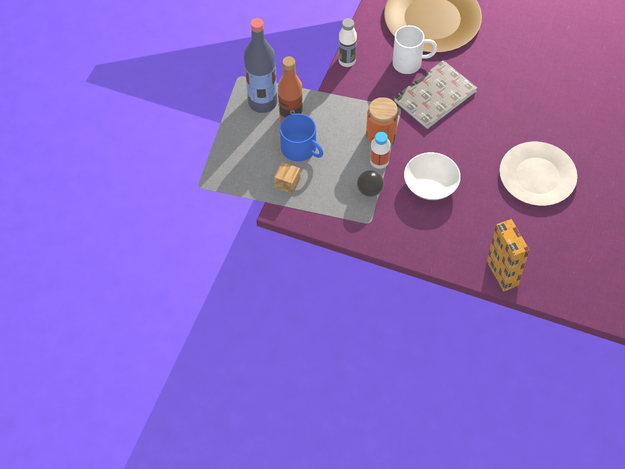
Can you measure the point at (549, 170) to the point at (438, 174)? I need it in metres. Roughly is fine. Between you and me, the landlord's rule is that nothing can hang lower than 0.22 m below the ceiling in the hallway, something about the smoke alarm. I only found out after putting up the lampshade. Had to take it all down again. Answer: 0.3 m.
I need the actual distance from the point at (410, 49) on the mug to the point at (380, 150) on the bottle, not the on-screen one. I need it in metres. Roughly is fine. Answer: 0.3 m.
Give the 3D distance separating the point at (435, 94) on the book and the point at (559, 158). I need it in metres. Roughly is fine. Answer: 0.4 m.
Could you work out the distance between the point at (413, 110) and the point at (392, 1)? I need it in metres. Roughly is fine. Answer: 0.4 m.
